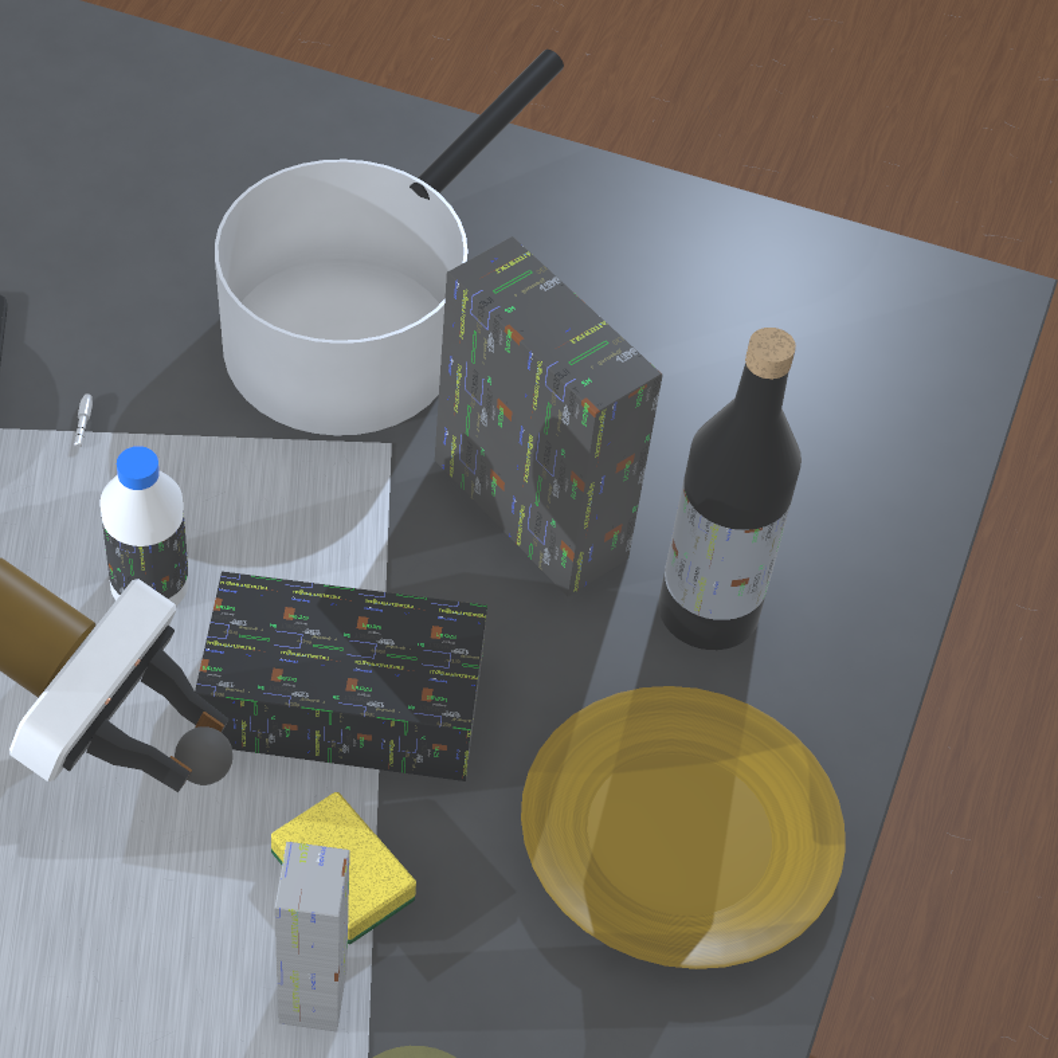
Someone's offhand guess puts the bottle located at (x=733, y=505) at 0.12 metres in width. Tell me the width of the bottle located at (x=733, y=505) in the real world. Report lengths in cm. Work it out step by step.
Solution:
Distance ≈ 156.6 cm
Edges: (684, 473), (789, 502)
Span in the image = √((789 - 684)² + (502 - 473)²) = 109 px
Focal length ≈ 2270 px
Physical span = distance · span in the image / focal length = 156.6 · 109 / 2270 = 7.5 cm
